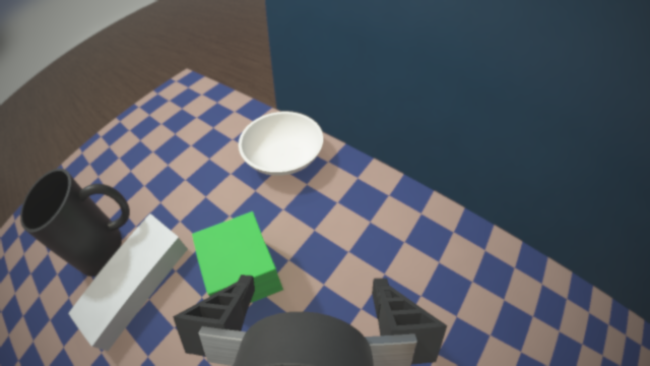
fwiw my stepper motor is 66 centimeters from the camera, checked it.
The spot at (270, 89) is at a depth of 197 centimeters.
